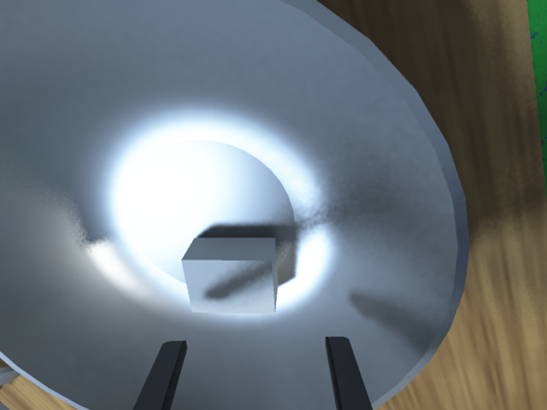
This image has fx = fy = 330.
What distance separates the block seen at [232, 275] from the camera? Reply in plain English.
The camera is 13cm from the block seen at [232, 275].

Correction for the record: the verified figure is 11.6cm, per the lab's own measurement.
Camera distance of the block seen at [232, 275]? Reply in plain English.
That's 11.6cm.

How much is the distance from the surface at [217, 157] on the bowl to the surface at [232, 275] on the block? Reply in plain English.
It comes to 4.2cm.

